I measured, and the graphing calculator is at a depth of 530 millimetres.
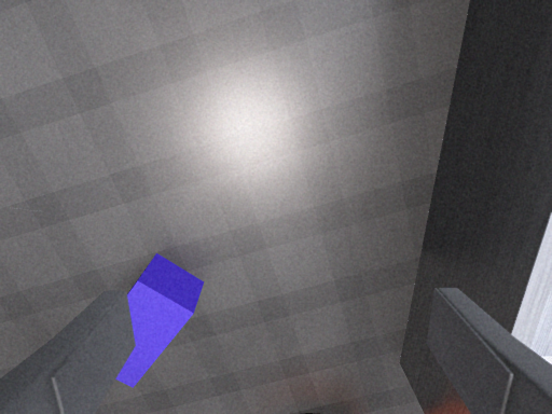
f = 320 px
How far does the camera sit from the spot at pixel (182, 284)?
Around 157 millimetres.
